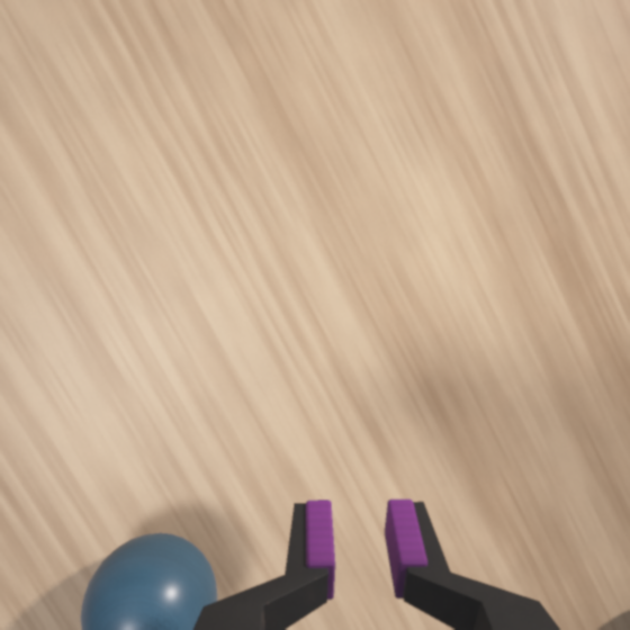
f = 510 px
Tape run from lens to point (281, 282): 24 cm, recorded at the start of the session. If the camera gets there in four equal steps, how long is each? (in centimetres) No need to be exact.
It works out to 6 cm.

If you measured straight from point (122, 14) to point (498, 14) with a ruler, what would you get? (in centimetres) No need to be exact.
Straight line: 17 cm.

